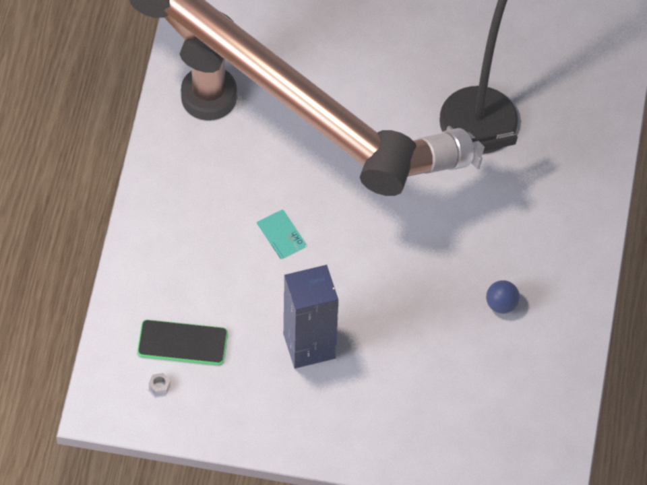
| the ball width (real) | 0.06 metres |
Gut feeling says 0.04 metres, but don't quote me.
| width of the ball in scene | 0.06 metres |
